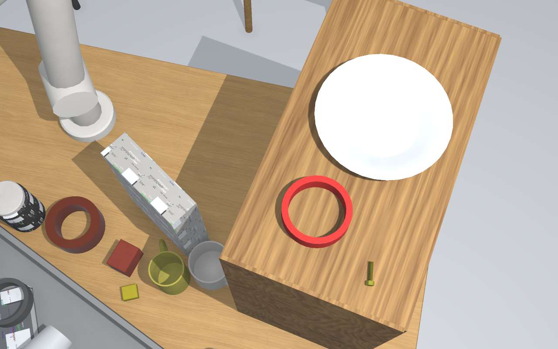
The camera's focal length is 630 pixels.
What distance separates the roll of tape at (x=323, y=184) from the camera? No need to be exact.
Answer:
About 85 cm
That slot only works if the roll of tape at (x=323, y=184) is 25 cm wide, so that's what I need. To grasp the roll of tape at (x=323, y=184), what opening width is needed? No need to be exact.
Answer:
About 9 cm
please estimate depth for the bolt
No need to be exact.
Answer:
About 82 cm
